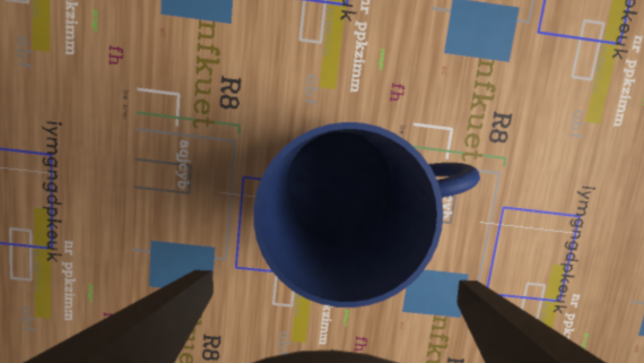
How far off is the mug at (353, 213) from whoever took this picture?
0.268 meters
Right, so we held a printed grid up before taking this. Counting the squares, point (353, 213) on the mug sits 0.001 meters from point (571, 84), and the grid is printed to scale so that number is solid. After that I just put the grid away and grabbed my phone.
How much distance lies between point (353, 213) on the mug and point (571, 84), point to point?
I think there's been a mix-up: it looks like 0.198 meters, not 0.001 meters.
